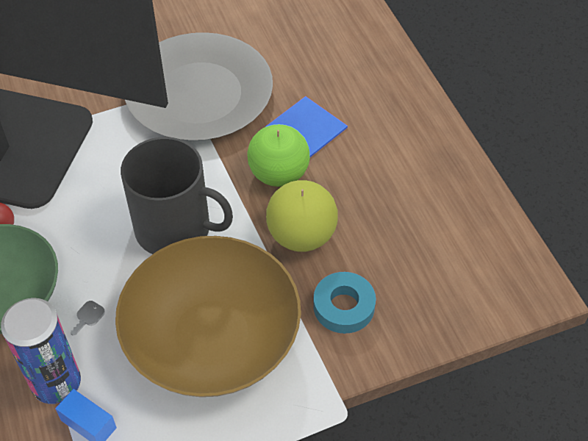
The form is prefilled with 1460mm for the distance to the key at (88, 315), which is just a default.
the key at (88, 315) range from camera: 1047mm
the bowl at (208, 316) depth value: 1046mm
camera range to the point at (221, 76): 1267mm
